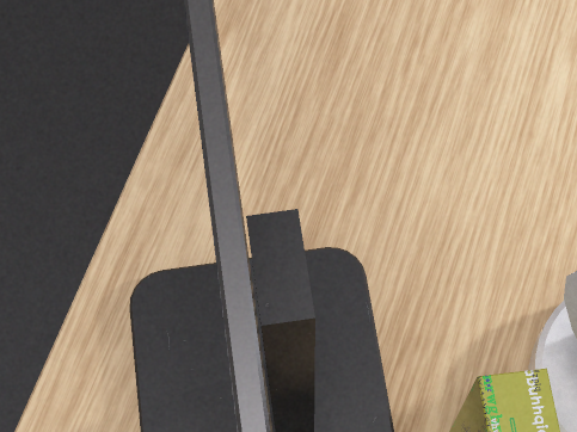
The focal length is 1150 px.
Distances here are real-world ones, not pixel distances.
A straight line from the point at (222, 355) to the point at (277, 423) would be 101 mm long.
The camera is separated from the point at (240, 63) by 901 mm.
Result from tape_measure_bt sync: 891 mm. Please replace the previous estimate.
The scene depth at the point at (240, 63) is 891 mm.
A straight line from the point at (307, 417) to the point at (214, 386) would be 103 mm long.
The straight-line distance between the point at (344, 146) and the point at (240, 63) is 107 mm.
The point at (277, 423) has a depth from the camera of 703 mm.
